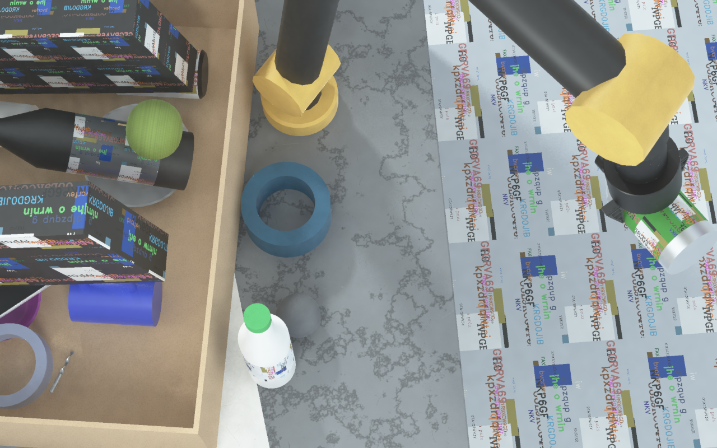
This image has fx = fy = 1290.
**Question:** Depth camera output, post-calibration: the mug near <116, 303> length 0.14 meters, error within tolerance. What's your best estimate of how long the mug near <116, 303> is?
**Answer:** 0.14 meters.

